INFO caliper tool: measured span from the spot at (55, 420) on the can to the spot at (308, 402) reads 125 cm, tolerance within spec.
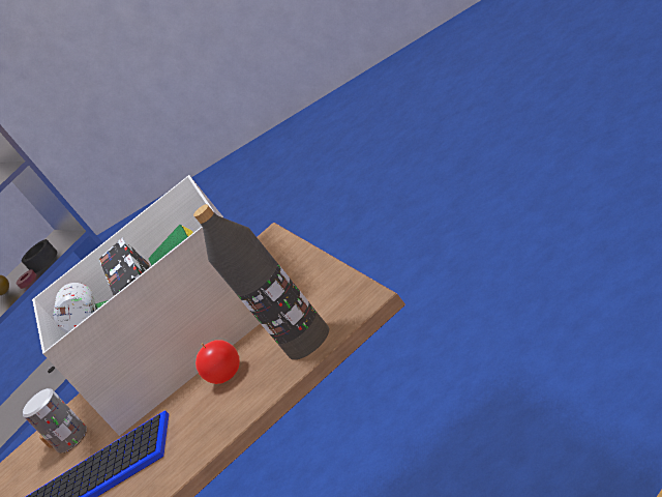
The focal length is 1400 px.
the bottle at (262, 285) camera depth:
208 cm
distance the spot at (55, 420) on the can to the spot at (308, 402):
125 cm
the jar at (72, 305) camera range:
236 cm
